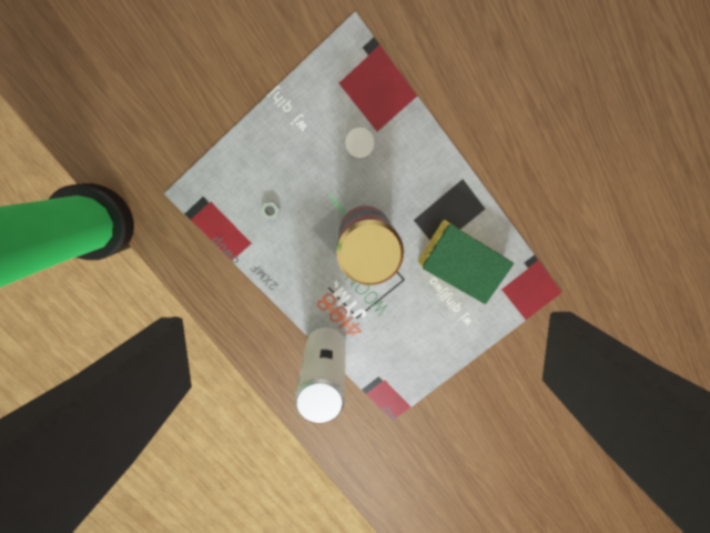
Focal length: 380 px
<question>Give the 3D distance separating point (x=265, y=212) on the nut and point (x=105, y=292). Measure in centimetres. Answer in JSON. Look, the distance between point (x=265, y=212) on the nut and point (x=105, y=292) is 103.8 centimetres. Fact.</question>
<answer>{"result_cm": 103.8}</answer>
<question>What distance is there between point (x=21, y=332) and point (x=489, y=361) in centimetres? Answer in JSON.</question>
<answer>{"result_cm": 144.6}</answer>
